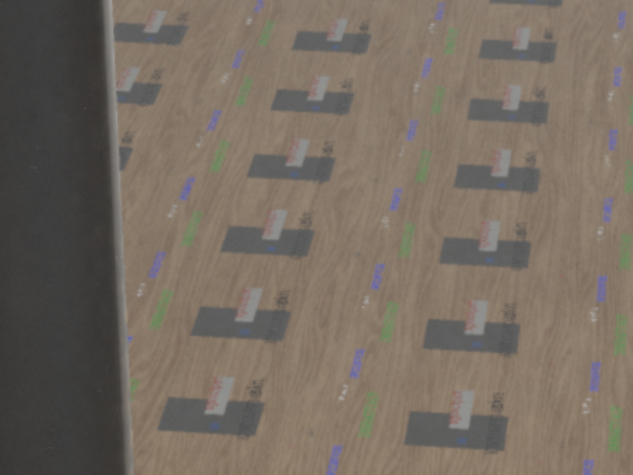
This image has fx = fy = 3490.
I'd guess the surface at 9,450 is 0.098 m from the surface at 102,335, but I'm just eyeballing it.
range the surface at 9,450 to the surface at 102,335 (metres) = 0.047
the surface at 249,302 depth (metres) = 3.918
